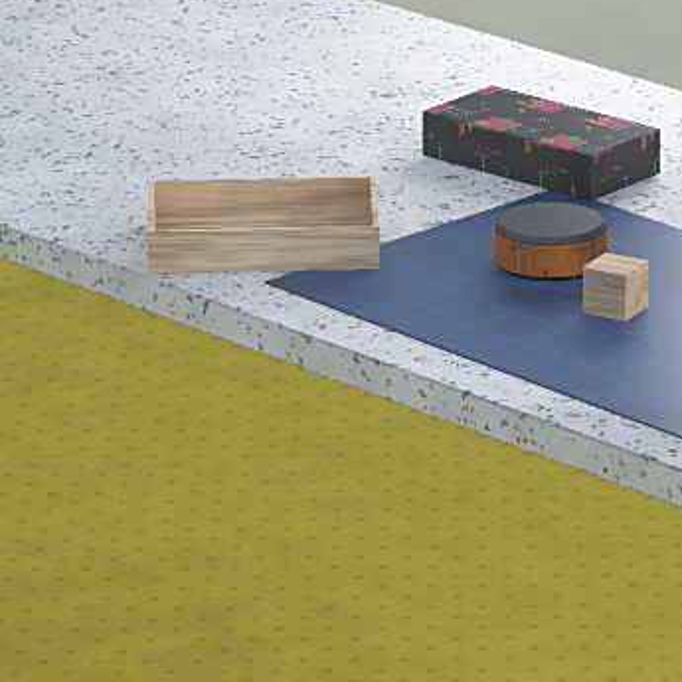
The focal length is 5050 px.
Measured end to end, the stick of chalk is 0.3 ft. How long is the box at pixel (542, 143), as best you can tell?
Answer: 0.6 ft
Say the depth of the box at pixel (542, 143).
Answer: 12.8 ft
